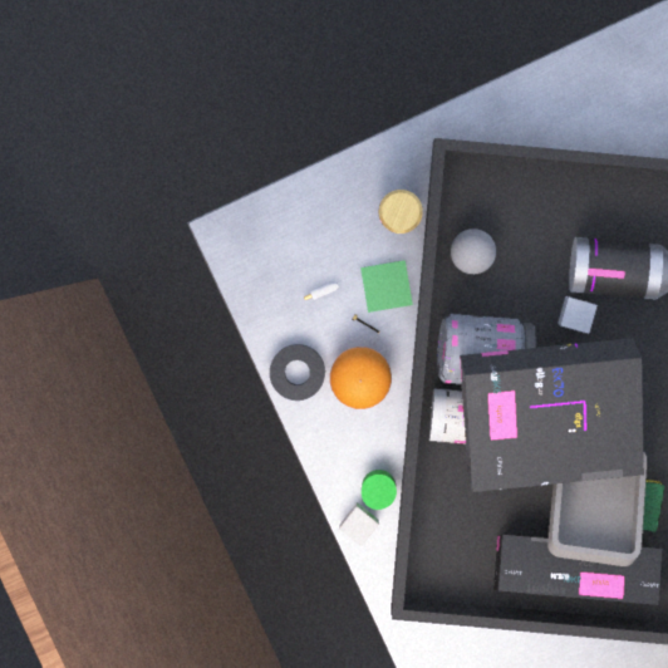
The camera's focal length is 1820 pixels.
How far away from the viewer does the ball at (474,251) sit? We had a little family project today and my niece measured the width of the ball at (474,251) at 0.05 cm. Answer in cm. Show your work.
0.05 cm can't be right, so I'll go by the picture.
Actual size ≈ 5.5 cm
Endpoints: (451, 251), (495, 251)
Apparent size = 495 - 451 = 44 px
Depth = focal length × actual size / apparent size = 1820 × 5.5 / 44 = 227.5 cm
